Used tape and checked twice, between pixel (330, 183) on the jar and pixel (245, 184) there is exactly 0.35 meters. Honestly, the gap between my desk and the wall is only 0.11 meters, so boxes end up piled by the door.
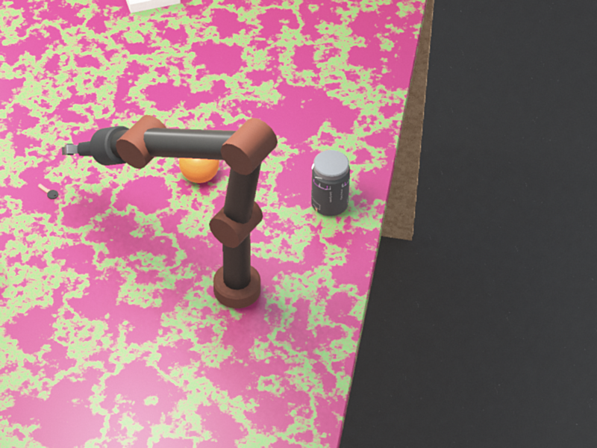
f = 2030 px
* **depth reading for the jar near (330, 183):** 3.68 meters
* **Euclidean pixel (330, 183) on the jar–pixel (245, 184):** 0.35 meters
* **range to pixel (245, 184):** 3.36 meters
